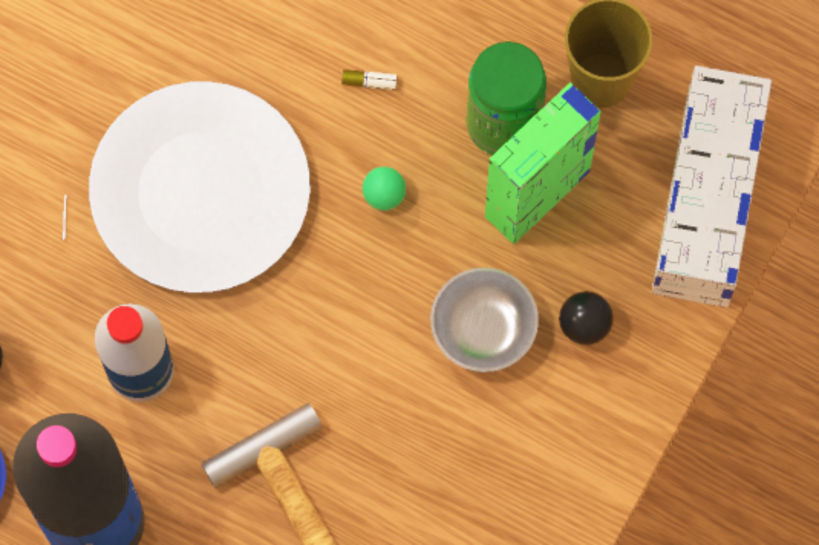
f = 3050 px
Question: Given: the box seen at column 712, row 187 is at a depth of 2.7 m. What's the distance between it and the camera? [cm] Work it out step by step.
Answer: Depth = 270.0 cm (your figure)
There's nothing to calculate: the depth is 270.0 cm.
